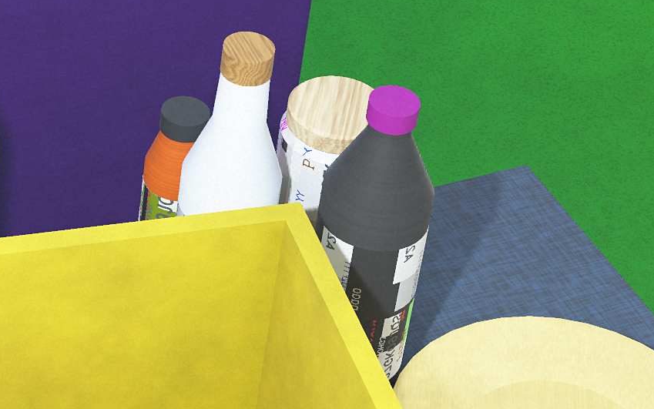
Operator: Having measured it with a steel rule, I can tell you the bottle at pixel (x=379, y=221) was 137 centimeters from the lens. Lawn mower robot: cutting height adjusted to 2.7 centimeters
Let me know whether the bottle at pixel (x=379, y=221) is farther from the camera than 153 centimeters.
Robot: no
